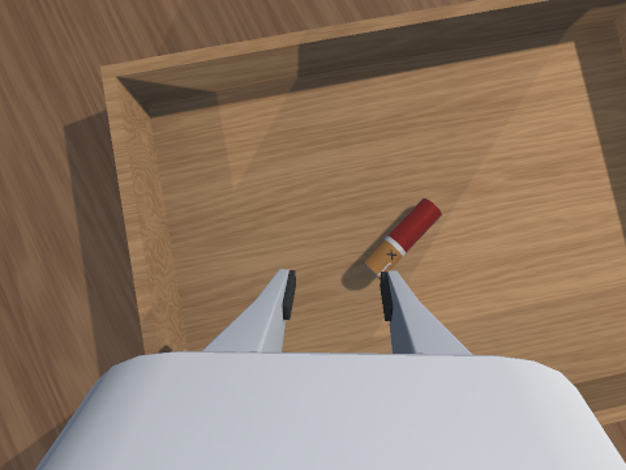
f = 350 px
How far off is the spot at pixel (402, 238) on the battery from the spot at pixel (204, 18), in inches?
About 7 inches.
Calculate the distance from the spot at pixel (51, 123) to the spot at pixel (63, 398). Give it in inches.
About 6.2 inches.
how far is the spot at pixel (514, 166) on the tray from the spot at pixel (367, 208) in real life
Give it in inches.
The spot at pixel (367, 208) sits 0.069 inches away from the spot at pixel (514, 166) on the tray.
It looks closer to 3.6 inches, so I'd double-check that 0.069 inches.
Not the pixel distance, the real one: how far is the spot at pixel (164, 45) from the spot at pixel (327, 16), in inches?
About 3.9 inches.
